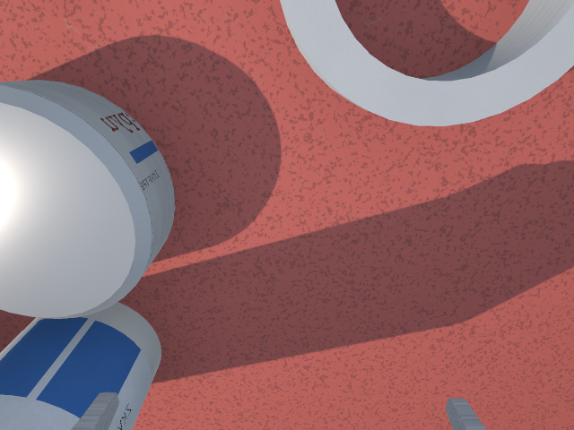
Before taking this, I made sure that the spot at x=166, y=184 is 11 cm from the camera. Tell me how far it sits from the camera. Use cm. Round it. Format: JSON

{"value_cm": 11}

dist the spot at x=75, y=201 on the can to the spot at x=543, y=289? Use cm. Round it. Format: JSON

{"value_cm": 17}

